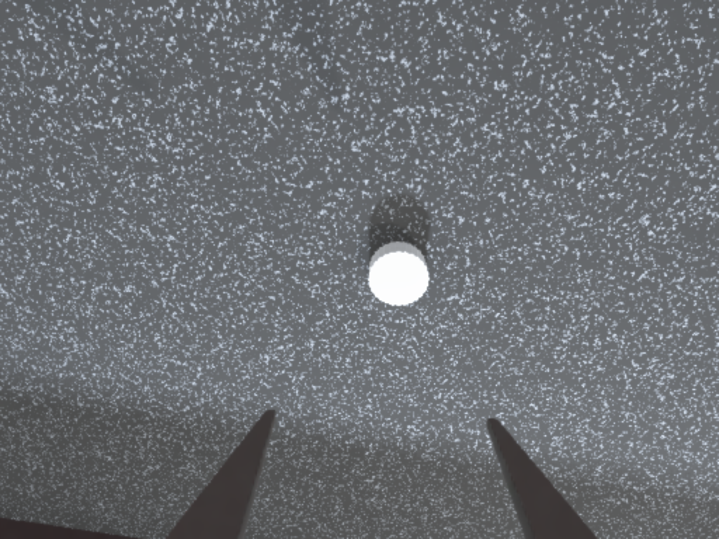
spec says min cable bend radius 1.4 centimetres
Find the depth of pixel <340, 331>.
About 26.9 centimetres
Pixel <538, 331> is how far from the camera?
About 25.9 centimetres
